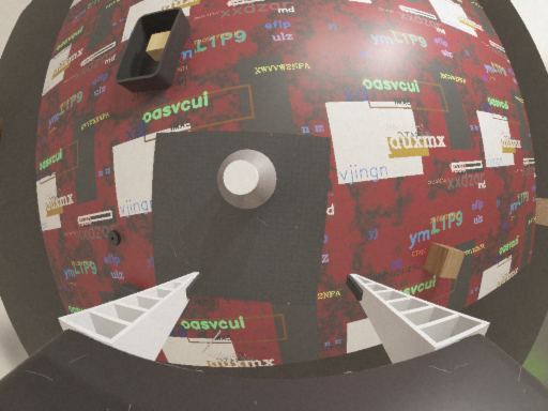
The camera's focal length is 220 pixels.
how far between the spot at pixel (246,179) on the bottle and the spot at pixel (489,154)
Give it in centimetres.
54.7
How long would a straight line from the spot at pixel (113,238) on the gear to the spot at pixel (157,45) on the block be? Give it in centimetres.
35.1
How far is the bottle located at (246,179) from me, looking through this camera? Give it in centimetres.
18.5
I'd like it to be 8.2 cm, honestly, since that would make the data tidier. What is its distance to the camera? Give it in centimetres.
18.5
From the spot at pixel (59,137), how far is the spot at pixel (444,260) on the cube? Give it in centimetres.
83.9
